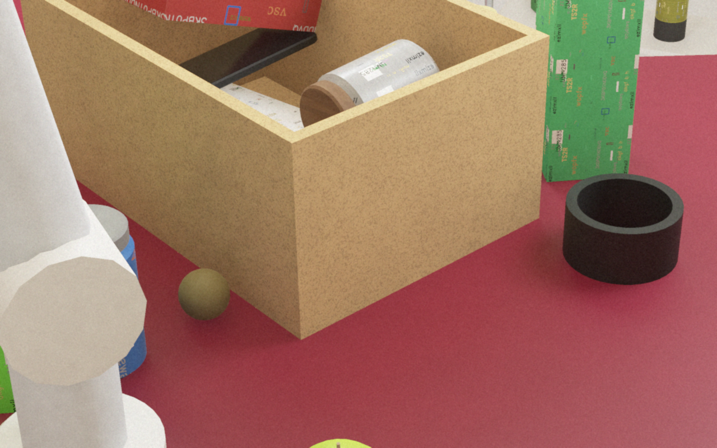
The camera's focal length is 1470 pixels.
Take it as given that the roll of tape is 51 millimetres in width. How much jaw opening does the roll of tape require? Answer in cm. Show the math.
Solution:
Actual size ~ 5.1 cm (from the question)
No estimate is needed, so the answer is 5.1 cm.
